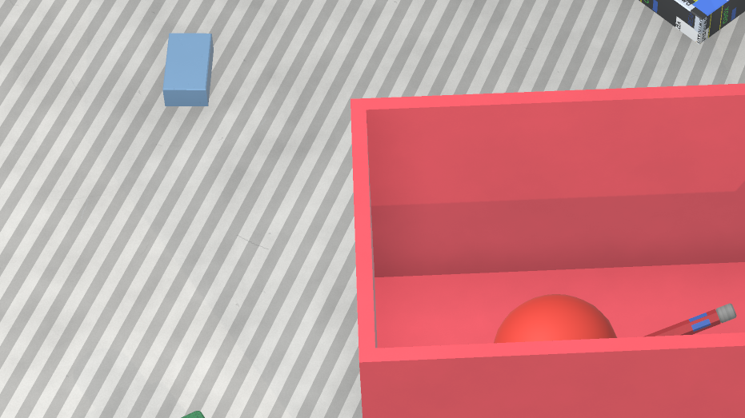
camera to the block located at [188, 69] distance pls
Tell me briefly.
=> The camera sees the block located at [188, 69] at a depth of 172 centimeters.
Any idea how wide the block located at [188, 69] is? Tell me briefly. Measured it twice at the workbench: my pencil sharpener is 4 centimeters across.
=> Measured across, the block located at [188, 69] comes to 3 centimeters.
